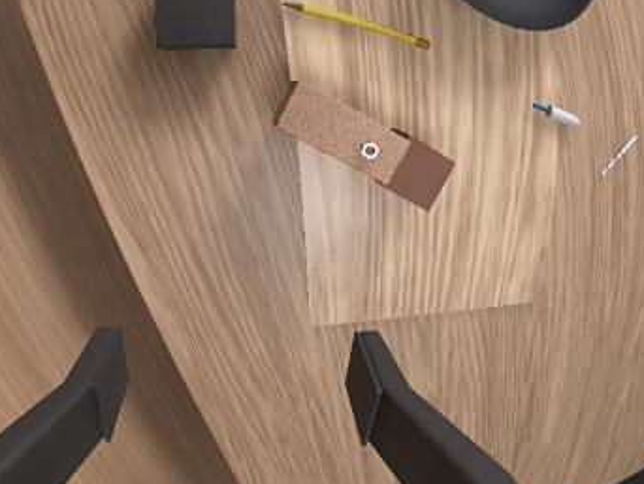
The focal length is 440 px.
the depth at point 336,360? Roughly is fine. 0.41 m
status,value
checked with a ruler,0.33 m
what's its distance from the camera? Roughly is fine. 0.33 m
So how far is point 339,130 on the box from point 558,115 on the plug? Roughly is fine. 0.17 m
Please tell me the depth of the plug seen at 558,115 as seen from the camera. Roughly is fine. 0.27 m
